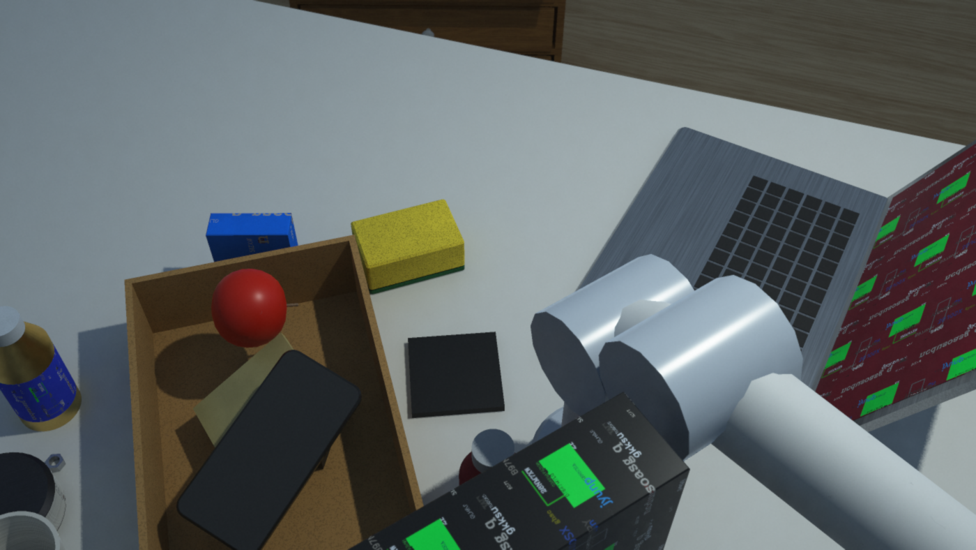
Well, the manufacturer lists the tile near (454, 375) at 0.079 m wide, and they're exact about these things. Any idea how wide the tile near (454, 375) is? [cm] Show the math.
True size = 7.9 cm (from the question)
There's nothing to calculate: the width is 7.9 cm.
